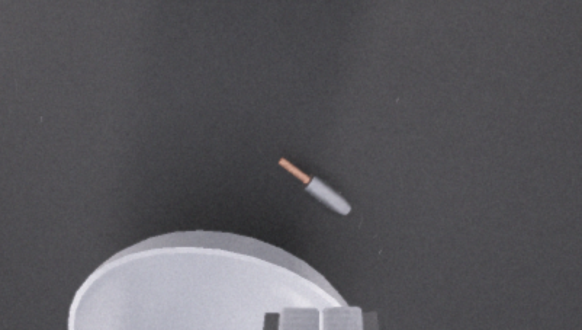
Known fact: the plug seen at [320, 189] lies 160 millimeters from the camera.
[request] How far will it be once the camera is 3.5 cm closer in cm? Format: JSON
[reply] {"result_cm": 12.5}
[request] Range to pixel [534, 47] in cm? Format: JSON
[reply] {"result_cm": 14.1}
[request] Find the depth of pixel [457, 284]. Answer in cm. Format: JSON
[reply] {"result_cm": 18.6}
